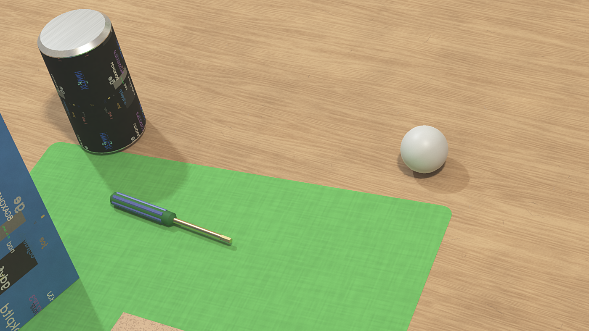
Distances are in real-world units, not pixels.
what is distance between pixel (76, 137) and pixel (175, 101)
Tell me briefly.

The straight-line distance between pixel (76, 137) and pixel (175, 101) is 4 inches.

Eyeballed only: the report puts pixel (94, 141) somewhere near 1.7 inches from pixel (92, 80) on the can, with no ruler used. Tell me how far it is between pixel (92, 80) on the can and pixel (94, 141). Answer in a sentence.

Between pixel (92, 80) on the can and pixel (94, 141), the distance is 2.8 inches.

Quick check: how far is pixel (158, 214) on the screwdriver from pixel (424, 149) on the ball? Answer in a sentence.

Taking depth into account, pixel (158, 214) on the screwdriver and pixel (424, 149) on the ball are 9 inches apart.

